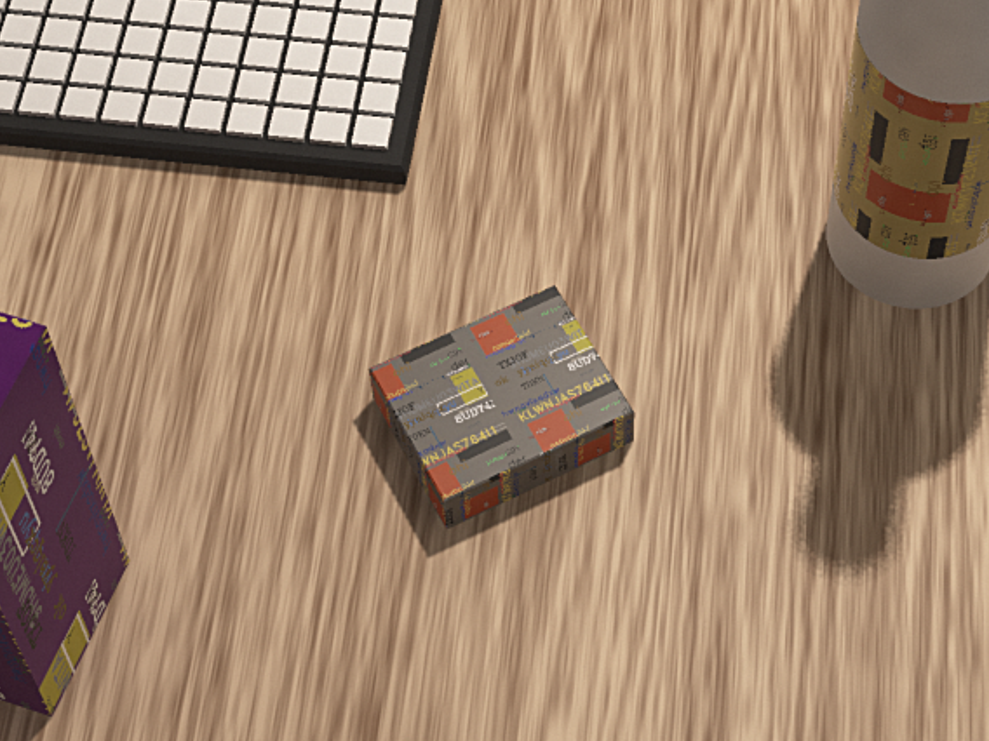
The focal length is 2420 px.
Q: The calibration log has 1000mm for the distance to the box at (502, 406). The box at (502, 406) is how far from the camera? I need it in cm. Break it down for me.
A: Distance from the camera = 100.0 cm (your figure)
No estimate is needed, so the answer is 100.0 cm.
